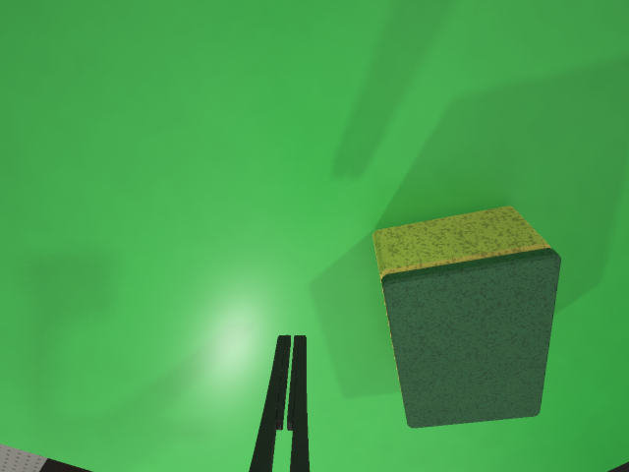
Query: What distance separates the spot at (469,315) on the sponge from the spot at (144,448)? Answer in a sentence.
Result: Going straight from the spot at (469,315) on the sponge to the spot at (144,448) covers 26.9cm.
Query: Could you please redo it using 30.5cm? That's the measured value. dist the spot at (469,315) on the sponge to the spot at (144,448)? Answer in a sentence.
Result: The distance from the spot at (469,315) on the sponge to the spot at (144,448) is 30.5cm.
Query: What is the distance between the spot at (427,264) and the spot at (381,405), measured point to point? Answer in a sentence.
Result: Taking depth into account, the spot at (427,264) and the spot at (381,405) are 16.1cm apart.
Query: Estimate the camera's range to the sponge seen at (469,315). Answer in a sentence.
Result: In camera coordinates, the sponge seen at (469,315) has a depth of 15.8cm.
